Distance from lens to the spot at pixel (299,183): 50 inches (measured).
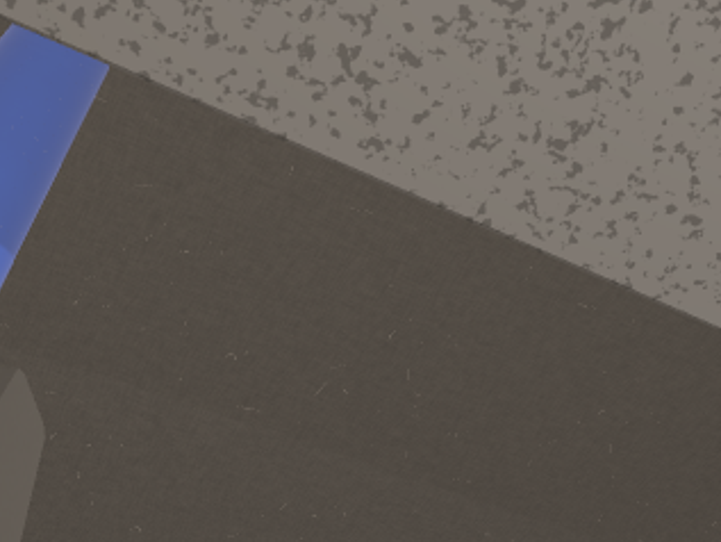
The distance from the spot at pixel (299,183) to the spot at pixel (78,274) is 12.7 inches.
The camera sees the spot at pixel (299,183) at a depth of 50 inches.
